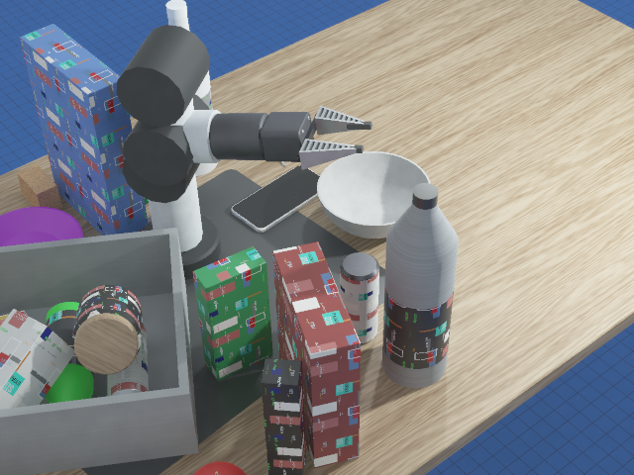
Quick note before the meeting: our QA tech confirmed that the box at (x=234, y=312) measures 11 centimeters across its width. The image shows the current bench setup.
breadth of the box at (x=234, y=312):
11 centimeters
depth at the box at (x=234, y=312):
166 centimeters
